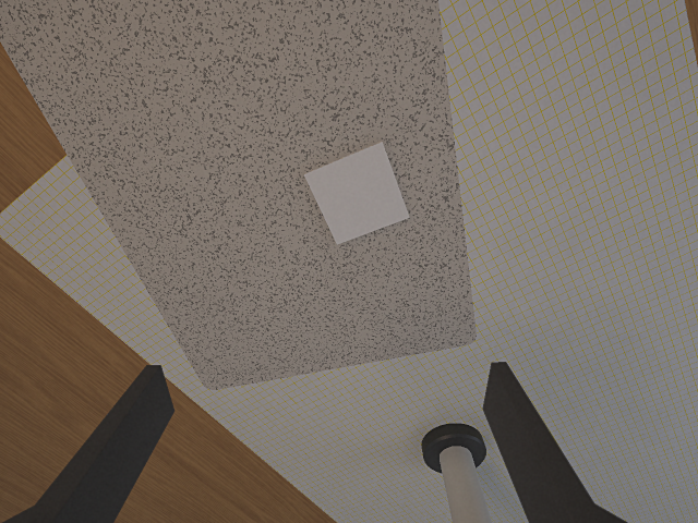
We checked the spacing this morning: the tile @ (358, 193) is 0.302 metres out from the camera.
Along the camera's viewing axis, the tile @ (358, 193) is 0.302 metres out.
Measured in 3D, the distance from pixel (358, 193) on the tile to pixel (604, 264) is 0.233 metres.
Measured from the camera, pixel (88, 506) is 0.074 metres away.
